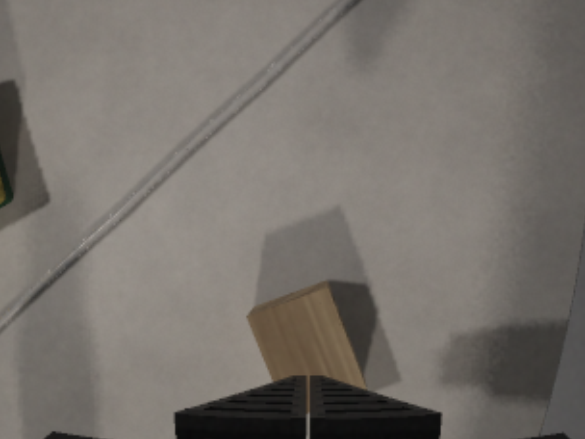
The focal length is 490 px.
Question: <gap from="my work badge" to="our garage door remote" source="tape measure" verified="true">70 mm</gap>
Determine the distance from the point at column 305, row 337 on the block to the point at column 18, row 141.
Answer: Approximately 168 mm.

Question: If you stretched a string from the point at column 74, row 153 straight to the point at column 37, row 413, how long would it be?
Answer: It's about 135 mm.

